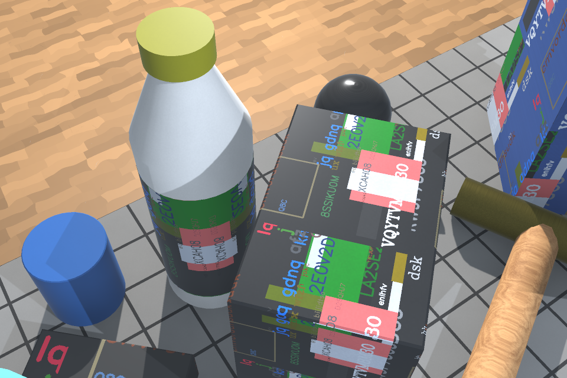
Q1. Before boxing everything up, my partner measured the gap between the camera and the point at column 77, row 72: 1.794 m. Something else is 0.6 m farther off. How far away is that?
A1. 2.394 m

